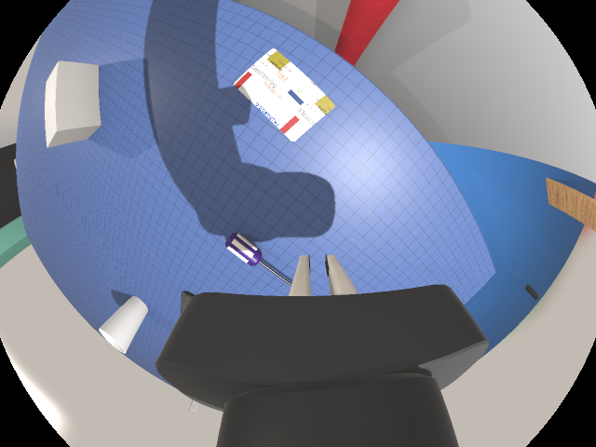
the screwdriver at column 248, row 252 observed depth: 0.202 m
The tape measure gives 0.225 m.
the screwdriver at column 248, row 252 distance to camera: 0.225 m
